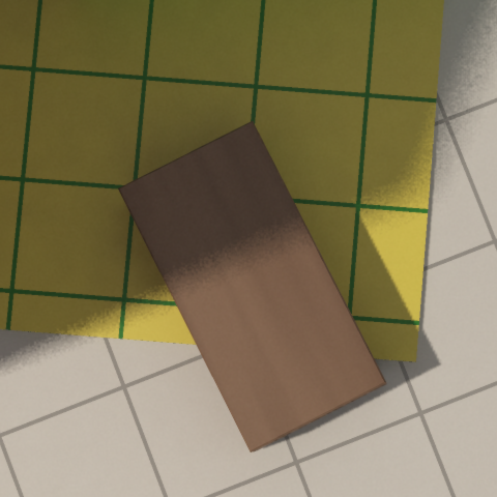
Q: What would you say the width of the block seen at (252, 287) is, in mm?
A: 28 millimeters.
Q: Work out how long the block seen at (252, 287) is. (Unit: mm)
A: 56 millimeters.
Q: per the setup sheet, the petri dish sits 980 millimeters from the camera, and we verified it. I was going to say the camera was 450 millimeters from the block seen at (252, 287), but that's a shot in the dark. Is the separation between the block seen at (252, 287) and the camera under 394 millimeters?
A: Yes.
